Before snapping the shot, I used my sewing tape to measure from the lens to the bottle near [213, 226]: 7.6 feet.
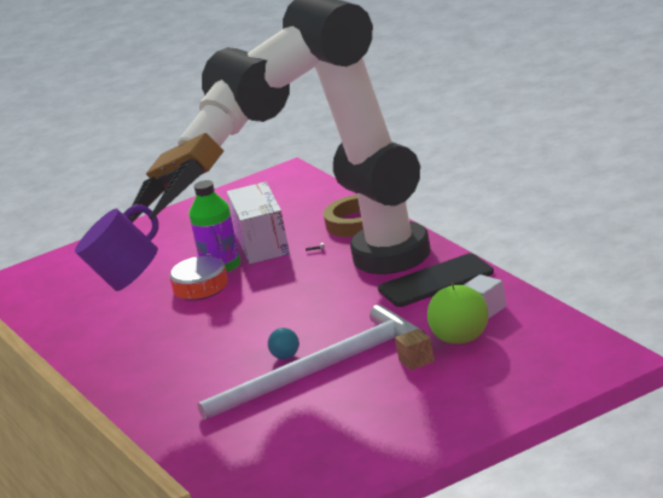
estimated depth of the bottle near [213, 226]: 7.6 feet
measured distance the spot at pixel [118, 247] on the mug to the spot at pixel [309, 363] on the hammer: 0.7 feet
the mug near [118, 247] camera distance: 6.7 feet
